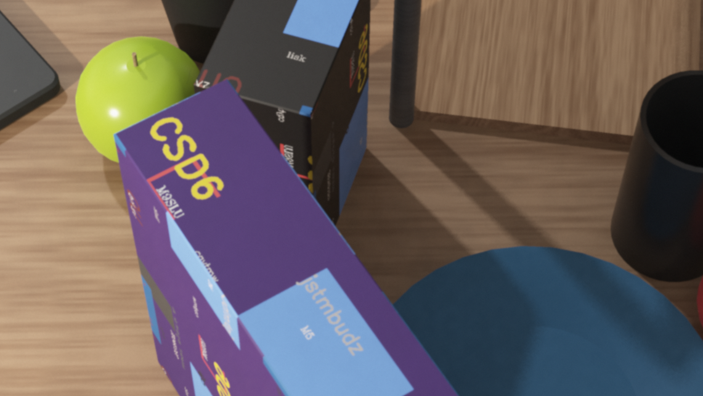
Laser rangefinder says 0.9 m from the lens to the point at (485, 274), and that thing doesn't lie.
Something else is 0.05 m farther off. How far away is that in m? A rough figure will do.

0.95

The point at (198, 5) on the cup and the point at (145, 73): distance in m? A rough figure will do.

0.06

